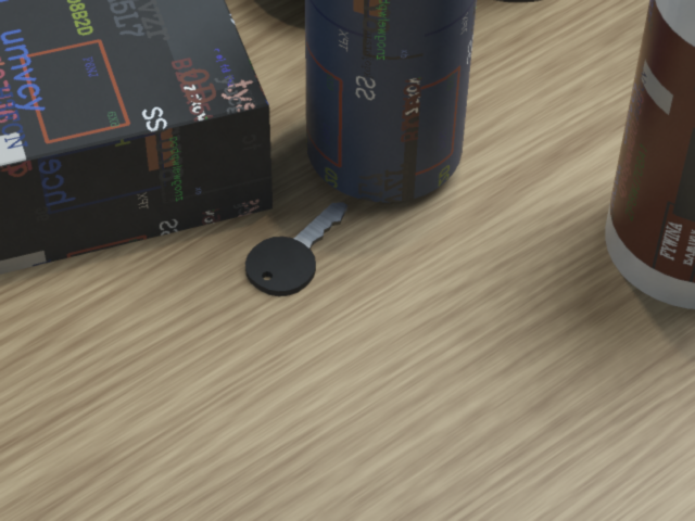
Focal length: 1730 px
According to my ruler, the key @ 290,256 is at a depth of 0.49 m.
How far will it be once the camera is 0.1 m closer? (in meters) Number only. 0.39
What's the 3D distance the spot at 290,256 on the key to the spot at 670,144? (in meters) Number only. 0.11
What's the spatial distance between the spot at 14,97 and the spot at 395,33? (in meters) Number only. 0.11
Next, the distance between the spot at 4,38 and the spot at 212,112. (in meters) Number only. 0.07
